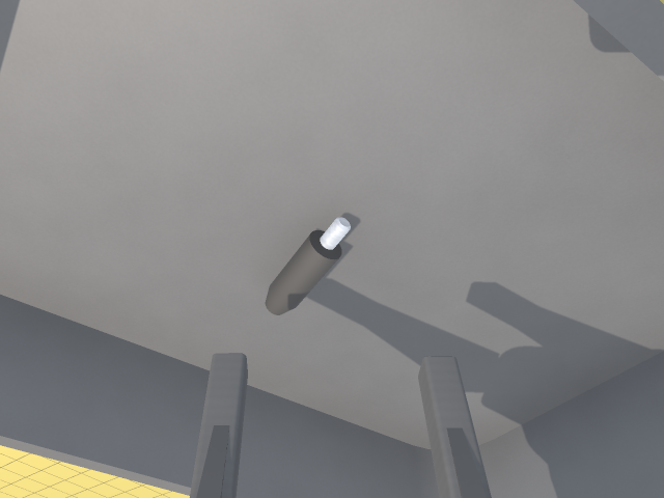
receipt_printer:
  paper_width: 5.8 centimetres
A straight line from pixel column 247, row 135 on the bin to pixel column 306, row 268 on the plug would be 4.6 centimetres long.
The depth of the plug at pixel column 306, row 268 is 17.2 centimetres.
